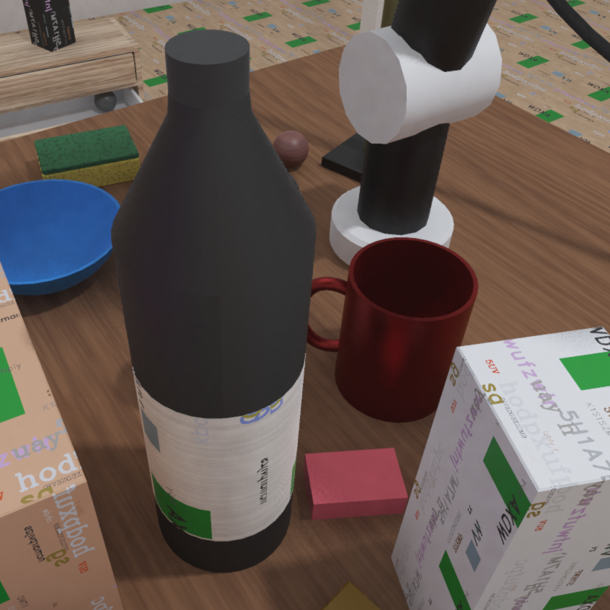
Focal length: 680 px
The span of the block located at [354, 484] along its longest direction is 6.3 centimeters.
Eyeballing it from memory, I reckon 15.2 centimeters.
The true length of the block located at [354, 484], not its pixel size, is 6.3 centimeters.
